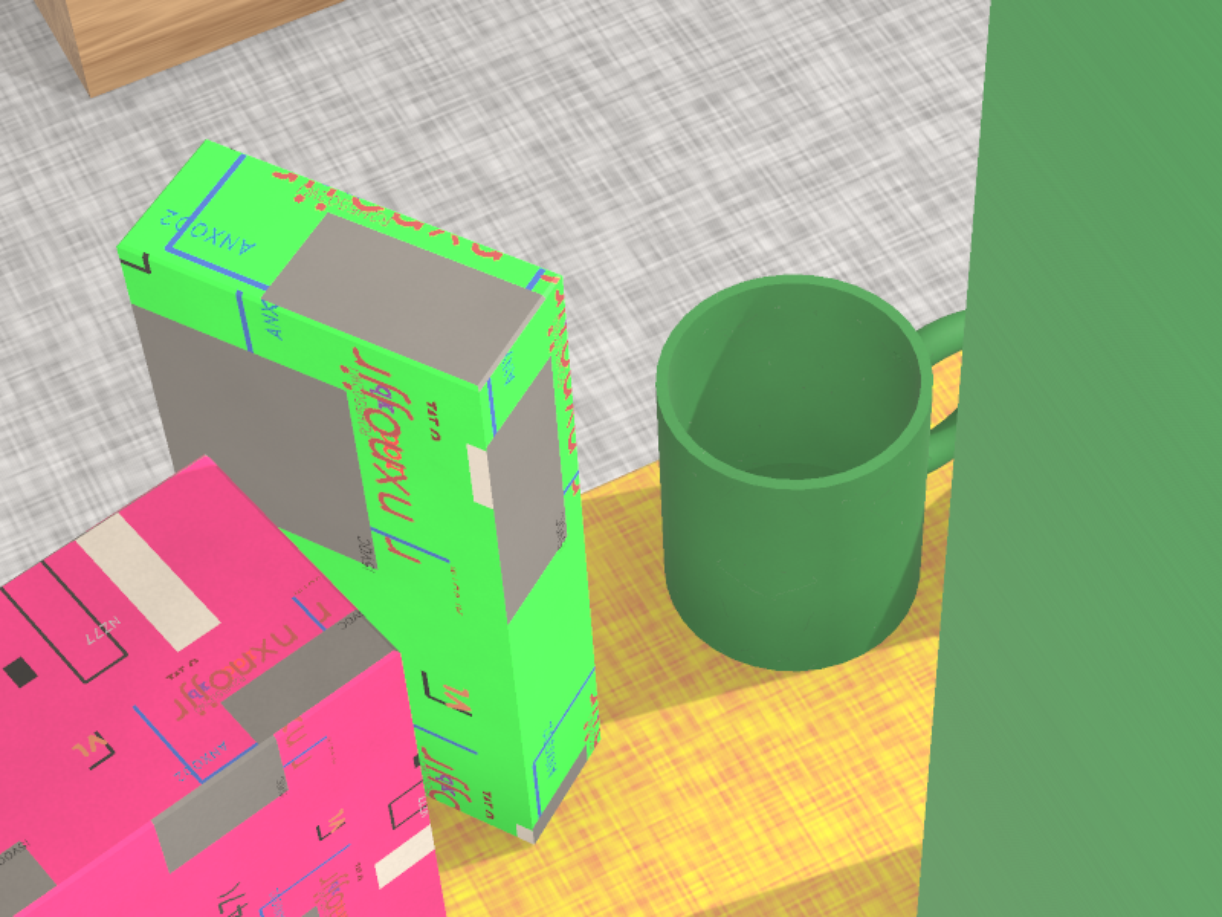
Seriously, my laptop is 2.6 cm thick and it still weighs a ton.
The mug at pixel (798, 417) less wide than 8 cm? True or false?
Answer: True.
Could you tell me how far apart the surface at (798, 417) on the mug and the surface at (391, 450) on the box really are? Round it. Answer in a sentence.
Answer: Going straight from the surface at (798, 417) on the mug to the surface at (391, 450) on the box covers 19 cm.
